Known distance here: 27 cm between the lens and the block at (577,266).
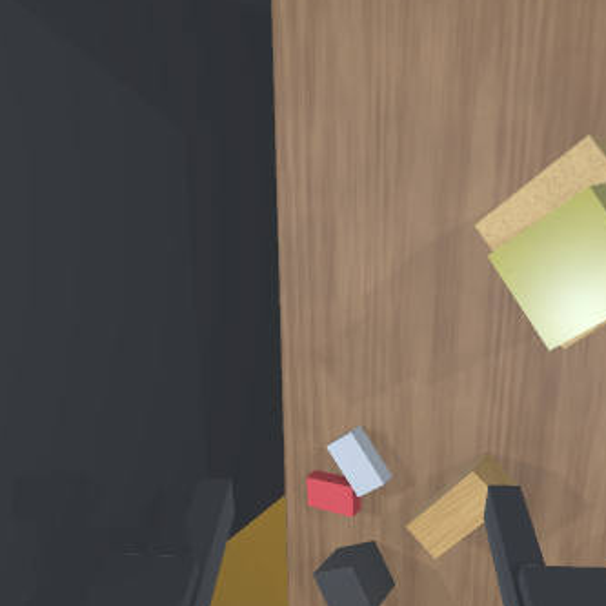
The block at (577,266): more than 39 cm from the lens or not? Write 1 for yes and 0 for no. 0
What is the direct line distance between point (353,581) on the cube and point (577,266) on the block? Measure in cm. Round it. 37
